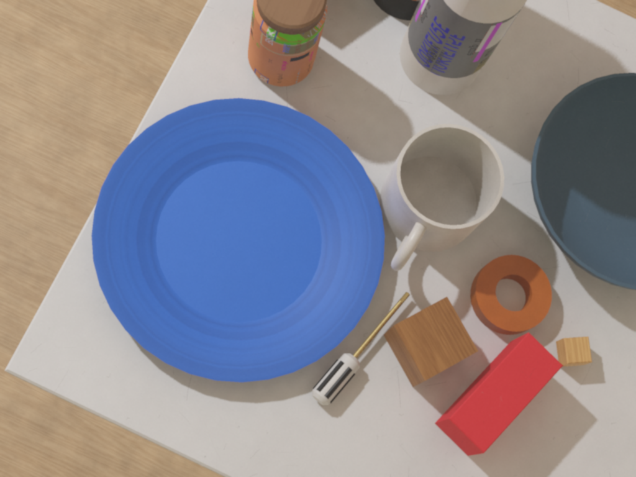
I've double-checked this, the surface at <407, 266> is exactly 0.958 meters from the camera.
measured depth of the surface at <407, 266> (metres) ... 0.958
